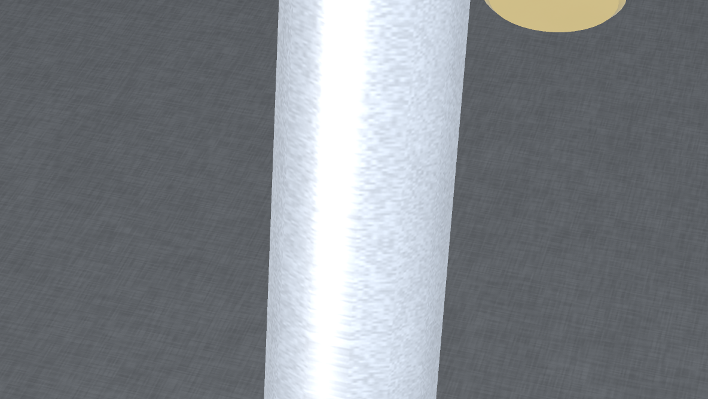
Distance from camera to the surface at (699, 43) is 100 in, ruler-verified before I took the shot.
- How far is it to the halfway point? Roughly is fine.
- 50 in
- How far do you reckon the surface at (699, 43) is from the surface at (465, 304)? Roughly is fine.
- 25 in
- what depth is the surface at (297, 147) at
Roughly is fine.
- 18 in
